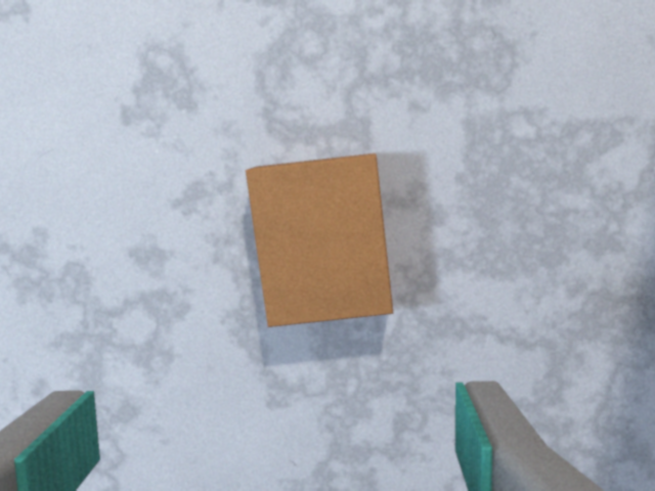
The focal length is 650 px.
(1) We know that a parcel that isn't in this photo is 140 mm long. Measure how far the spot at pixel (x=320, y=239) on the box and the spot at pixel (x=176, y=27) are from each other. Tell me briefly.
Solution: Approximately 114 mm.
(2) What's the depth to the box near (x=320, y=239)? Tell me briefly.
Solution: Looks like 273 mm.
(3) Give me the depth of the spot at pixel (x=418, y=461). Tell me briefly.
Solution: Maybe 319 mm.
